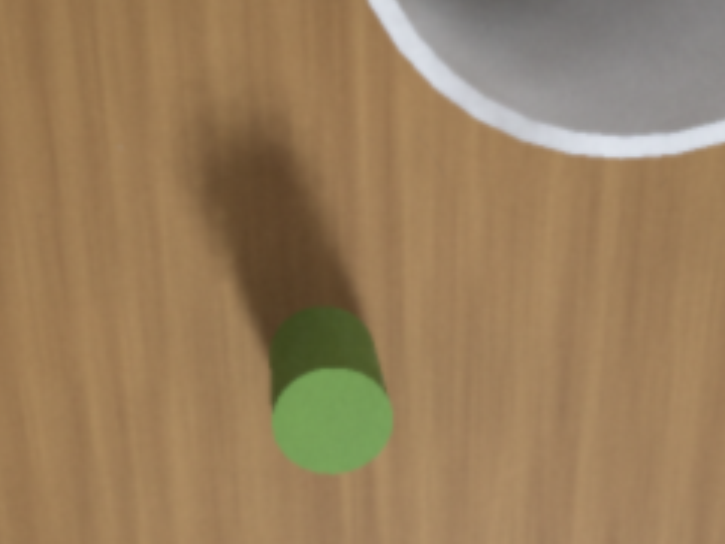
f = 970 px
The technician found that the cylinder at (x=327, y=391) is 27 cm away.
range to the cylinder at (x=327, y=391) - 27 cm
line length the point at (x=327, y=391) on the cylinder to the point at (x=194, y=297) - 6 cm
